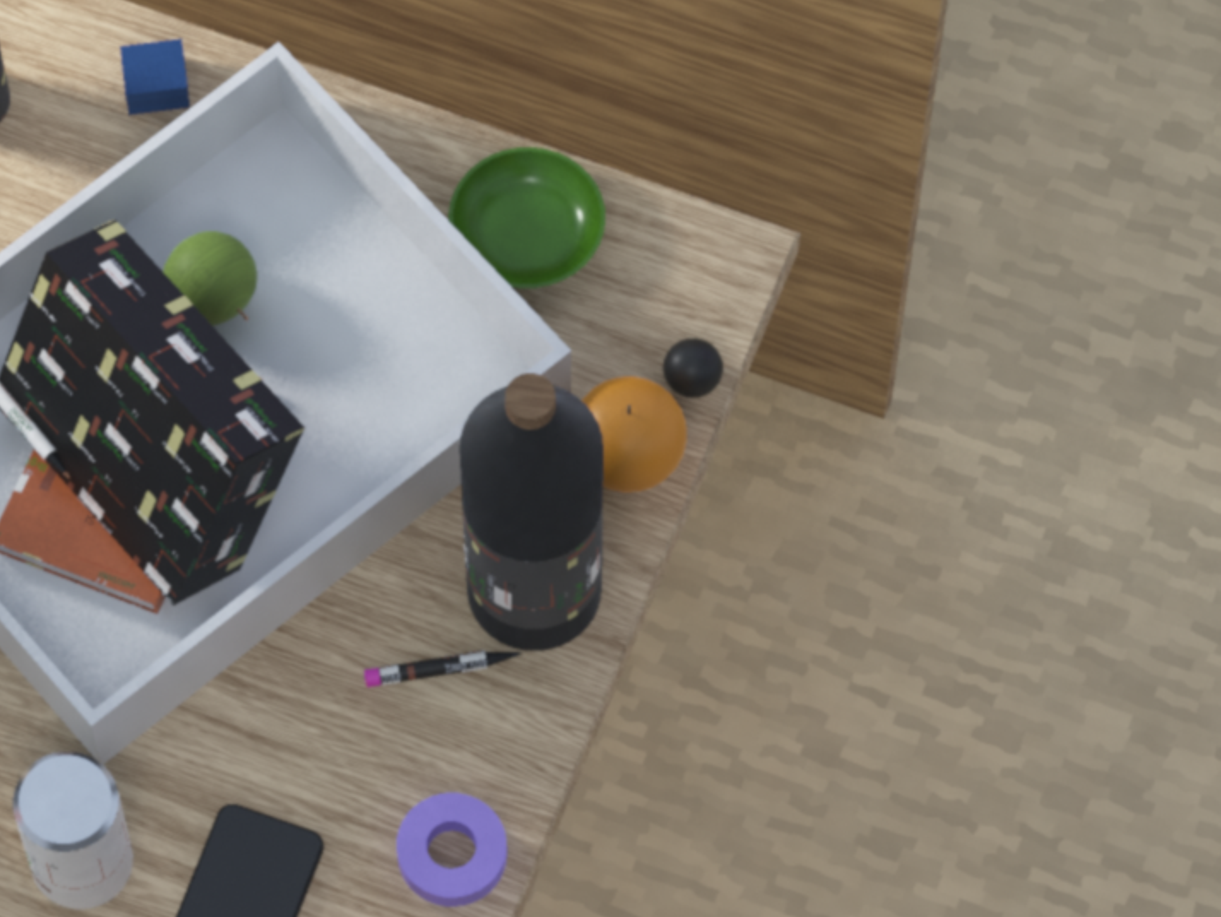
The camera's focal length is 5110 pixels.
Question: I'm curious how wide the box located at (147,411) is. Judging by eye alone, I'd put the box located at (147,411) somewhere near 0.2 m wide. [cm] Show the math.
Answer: Distance ≈ 329.9 cm
Opposite edges: (31, 289), (255, 534)
Span in pixels = √((255 − 31)² + (534 − 289)²) = 332 px
Actual span = distance × span in pixels / focal length = 329.9 × 332 / 5110 = 21.4 cm
